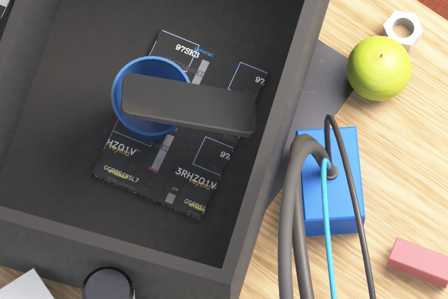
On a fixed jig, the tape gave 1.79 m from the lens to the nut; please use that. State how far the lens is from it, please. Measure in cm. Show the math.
Depth = 179.0 cm (as stated)
No estimate is needed, so the answer is 179.0 cm.
